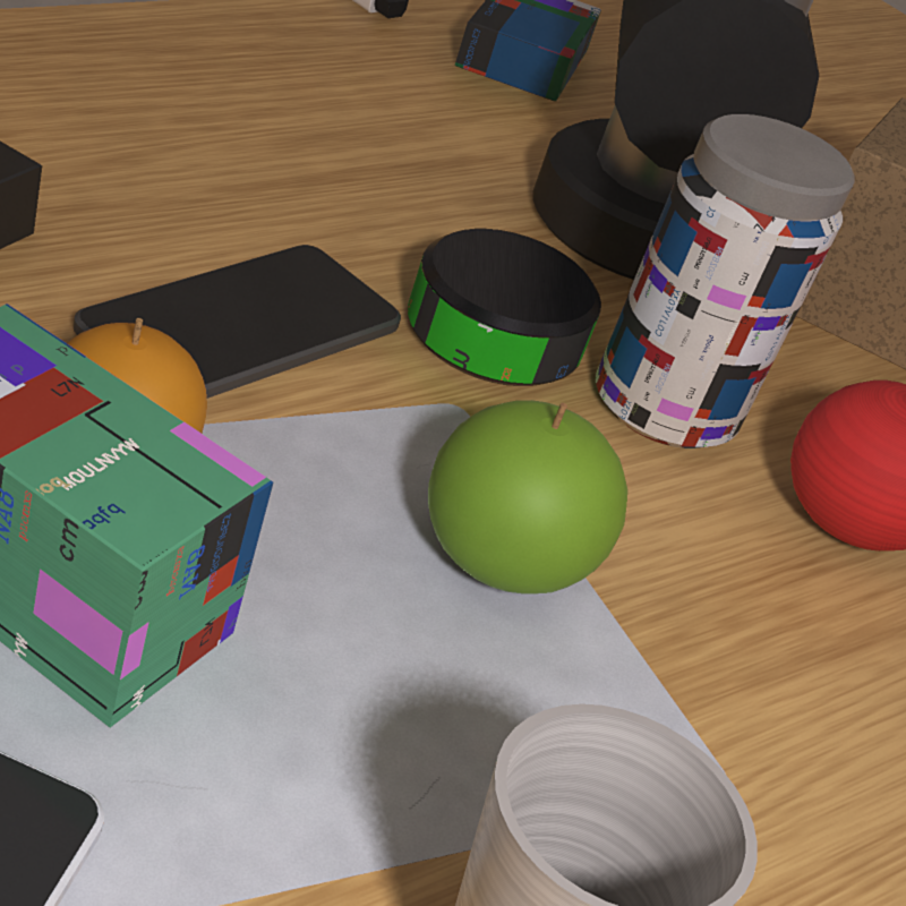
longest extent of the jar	14.5 centimeters
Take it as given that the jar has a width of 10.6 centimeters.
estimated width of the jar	10.6 centimeters
